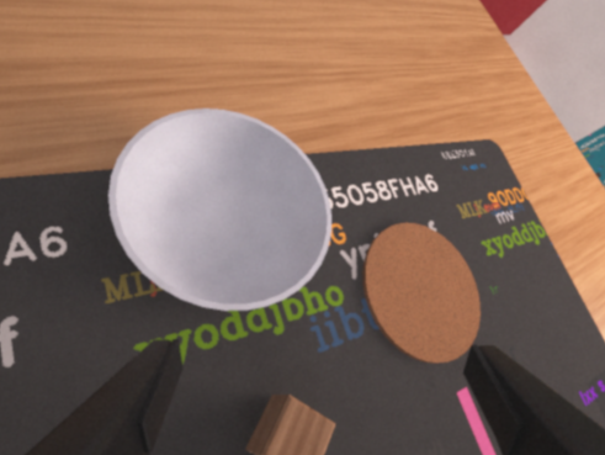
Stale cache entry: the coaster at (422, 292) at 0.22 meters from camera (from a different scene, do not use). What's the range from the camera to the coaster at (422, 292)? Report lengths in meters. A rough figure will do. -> 0.26
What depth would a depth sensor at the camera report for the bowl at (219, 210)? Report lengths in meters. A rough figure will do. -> 0.22
